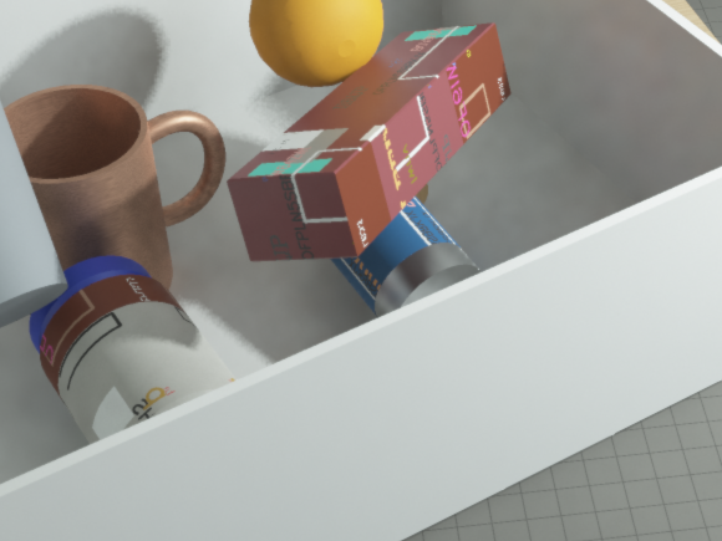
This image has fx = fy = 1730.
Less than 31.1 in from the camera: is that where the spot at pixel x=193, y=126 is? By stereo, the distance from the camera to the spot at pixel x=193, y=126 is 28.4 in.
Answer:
Yep.
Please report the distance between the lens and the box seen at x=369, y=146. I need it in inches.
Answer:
24.8 in.
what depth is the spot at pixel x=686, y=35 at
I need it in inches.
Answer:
Depth: 26.8 in.
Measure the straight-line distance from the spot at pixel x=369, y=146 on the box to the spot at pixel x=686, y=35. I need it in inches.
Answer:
5.7 in
